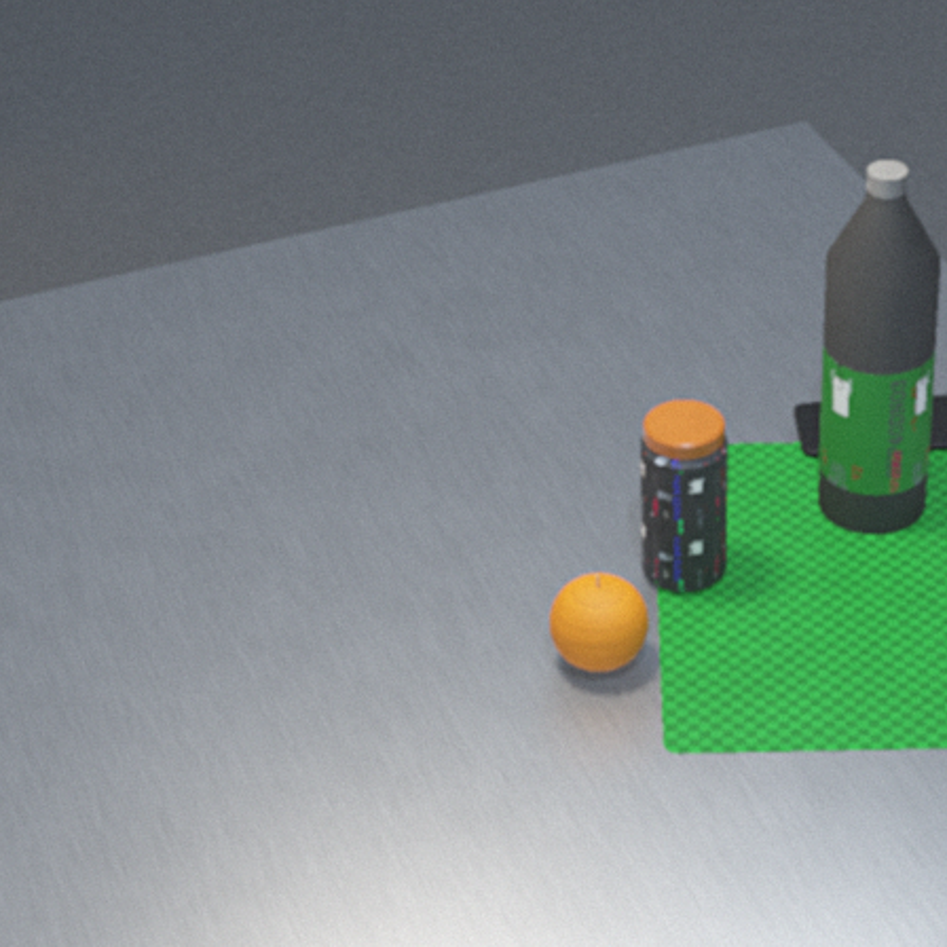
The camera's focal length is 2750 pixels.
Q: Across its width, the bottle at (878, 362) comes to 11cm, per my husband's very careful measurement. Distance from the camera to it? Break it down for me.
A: True size: about 11.0 cm (your figure)
Edge pixels: (823, 345), (935, 349)
Size in the image = sqrt((935 - 823)^2 + (349 - 345)^2) = 112 px
Depth = focal length * true size / size in the image = 2750 * 11.0 / 112 = 270.1 cm
